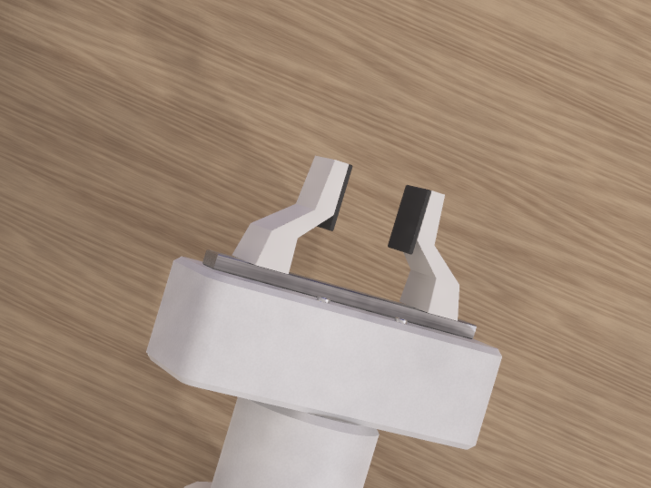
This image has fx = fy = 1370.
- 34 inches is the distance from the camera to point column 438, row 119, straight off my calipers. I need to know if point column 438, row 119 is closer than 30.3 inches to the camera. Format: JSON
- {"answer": false}
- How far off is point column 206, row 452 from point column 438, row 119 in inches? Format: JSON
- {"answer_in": 10}
